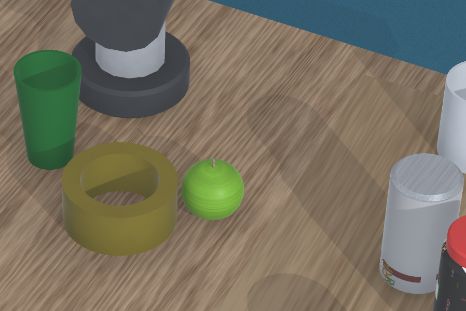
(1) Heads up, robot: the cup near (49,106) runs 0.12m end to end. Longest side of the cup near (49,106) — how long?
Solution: 0.12m
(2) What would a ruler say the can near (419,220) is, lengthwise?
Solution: 0.13m
